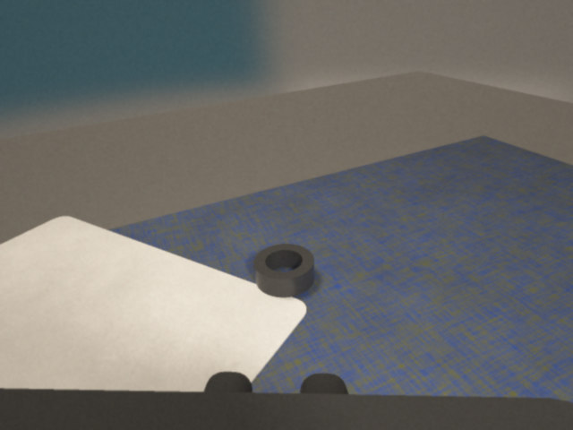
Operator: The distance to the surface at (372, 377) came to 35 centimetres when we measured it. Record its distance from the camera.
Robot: 35 centimetres, as you mentioned.
